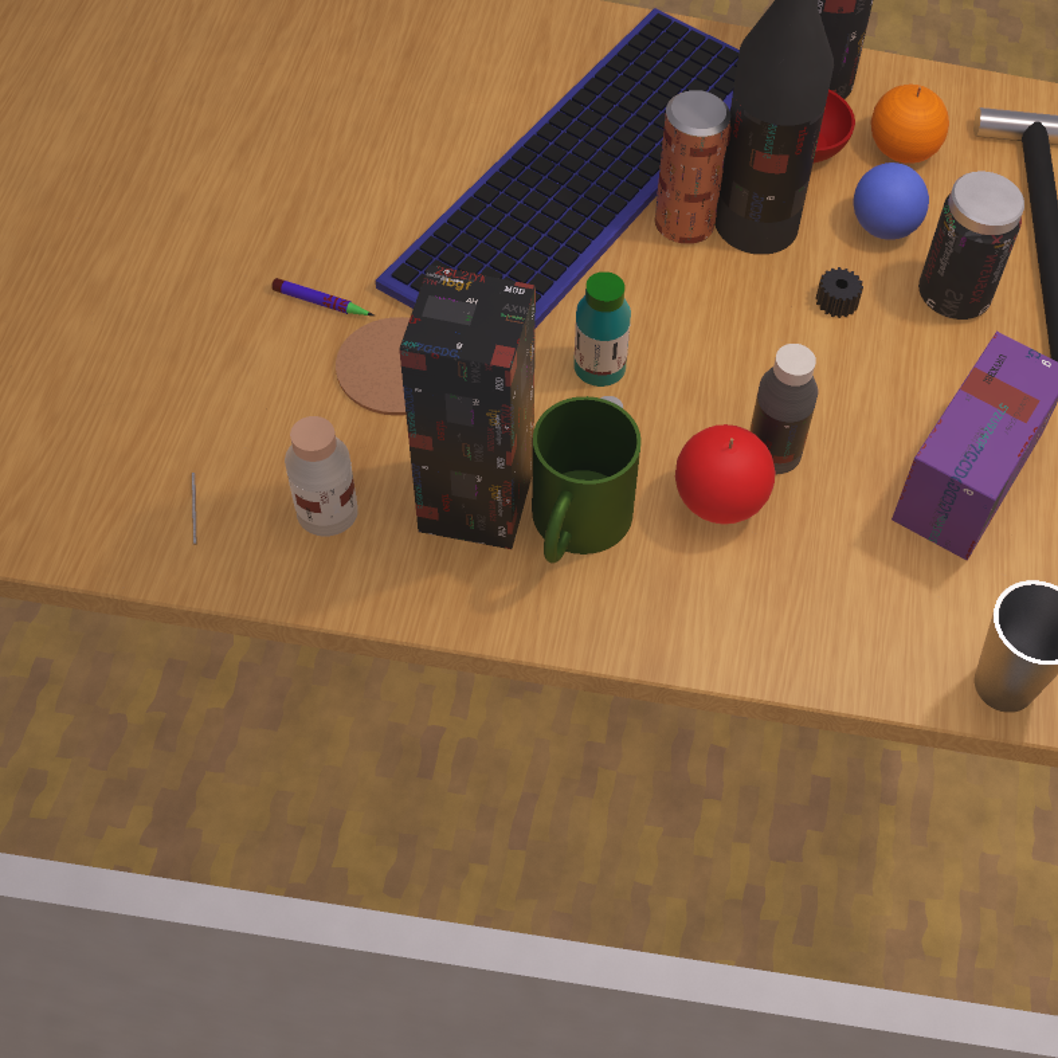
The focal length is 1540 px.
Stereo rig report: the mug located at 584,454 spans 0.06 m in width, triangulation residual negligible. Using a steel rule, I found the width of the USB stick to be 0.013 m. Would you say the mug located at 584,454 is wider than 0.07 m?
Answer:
no
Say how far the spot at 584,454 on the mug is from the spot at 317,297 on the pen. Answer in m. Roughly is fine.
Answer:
Straight line: 0.22 m.
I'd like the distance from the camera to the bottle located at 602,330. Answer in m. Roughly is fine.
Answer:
It's 0.97 m away.
